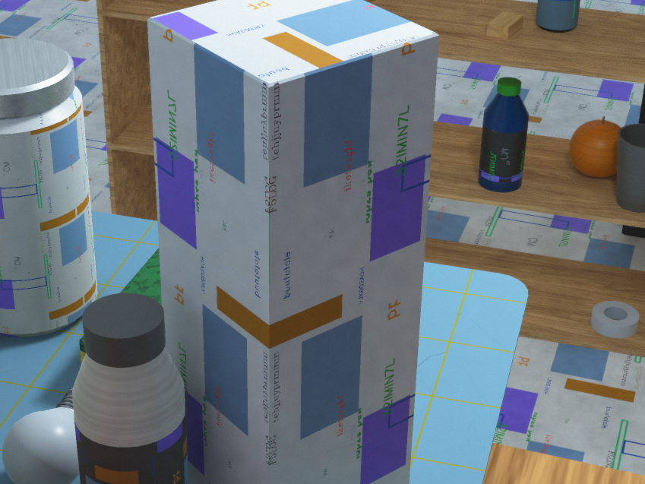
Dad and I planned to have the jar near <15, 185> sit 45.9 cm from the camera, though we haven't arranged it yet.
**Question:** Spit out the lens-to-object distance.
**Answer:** 62.1 cm

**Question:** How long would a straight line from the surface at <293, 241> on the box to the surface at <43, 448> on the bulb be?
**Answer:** 16.6 cm

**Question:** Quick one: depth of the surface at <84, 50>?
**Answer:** 261.5 cm

